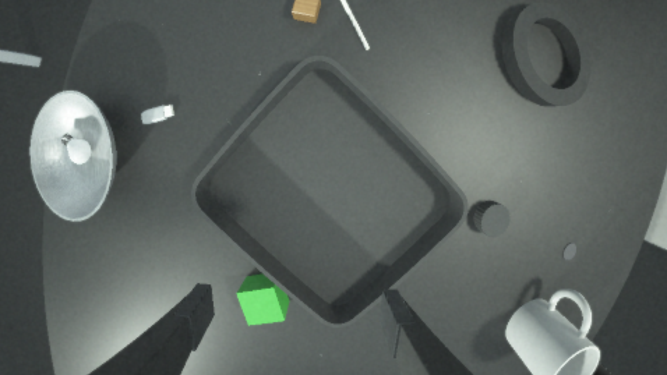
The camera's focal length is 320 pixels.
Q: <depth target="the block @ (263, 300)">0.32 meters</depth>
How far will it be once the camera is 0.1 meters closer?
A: 0.22 meters
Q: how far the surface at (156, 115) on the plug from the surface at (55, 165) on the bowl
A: 0.184 meters
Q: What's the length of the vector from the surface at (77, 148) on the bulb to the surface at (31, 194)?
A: 1.517 meters
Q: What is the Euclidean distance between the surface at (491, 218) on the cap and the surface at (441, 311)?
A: 0.135 meters
